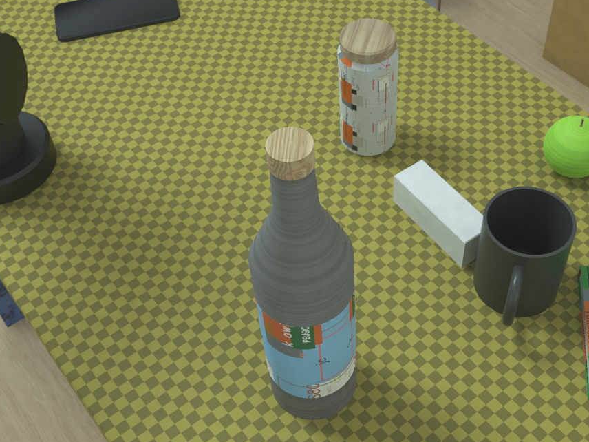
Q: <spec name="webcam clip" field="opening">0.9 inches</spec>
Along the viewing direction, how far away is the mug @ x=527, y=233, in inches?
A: 31.6
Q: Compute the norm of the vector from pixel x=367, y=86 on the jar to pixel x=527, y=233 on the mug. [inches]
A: 8.3
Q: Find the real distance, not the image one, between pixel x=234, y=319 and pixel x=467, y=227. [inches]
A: 9.3
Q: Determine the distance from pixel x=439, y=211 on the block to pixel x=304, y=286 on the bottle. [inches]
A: 10.7
